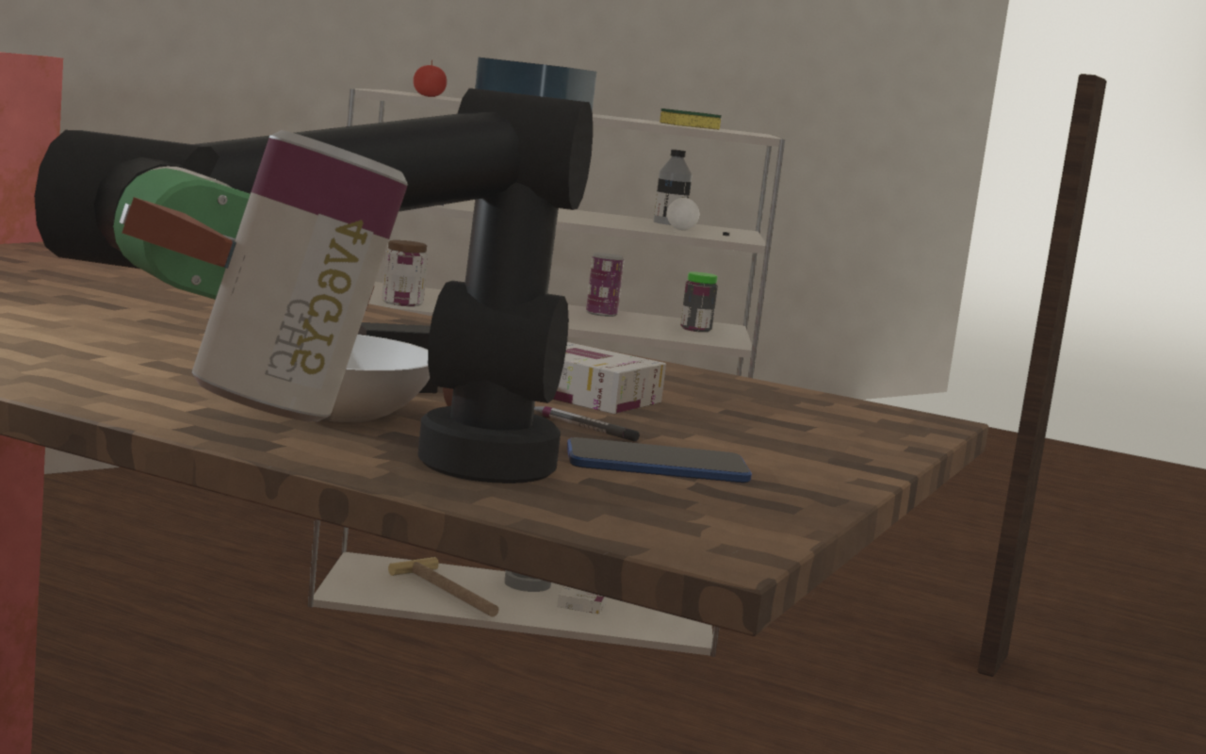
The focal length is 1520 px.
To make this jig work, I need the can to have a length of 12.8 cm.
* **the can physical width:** 6.3 cm
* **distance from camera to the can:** 67.2 cm
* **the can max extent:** 12.1 cm
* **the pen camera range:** 130 cm
